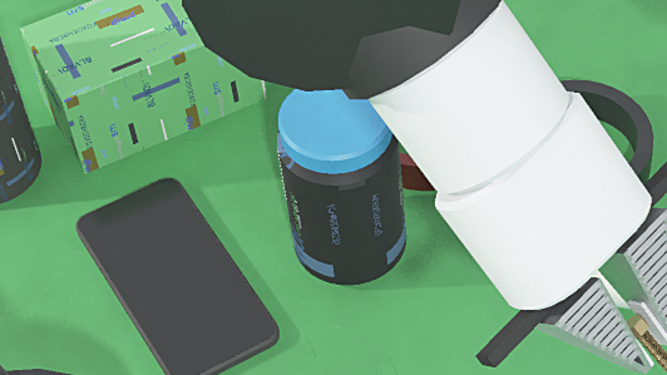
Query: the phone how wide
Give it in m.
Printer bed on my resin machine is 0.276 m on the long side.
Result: ~0.07 m
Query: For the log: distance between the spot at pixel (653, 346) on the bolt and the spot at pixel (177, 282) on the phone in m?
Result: ~0.388 m
